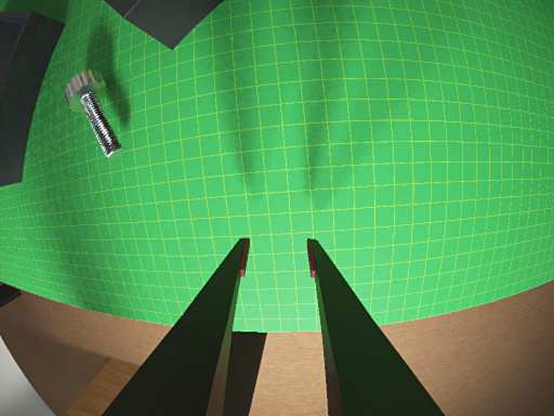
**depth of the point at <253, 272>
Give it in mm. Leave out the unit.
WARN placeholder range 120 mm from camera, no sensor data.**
123

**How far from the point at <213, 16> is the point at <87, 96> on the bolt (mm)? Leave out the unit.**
76

